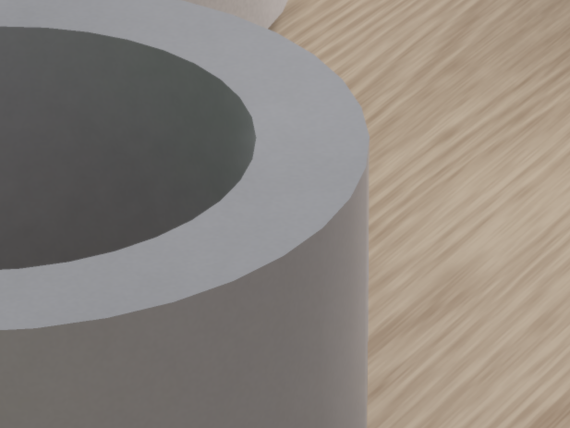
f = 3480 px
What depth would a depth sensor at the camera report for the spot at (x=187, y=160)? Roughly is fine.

52 centimeters.

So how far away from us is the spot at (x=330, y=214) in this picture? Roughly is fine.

47 centimeters.

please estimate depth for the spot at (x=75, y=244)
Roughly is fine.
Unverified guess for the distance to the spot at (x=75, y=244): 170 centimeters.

54 centimeters.

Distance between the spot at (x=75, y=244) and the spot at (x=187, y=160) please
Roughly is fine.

3 centimeters.

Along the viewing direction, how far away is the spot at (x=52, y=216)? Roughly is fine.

54 centimeters.

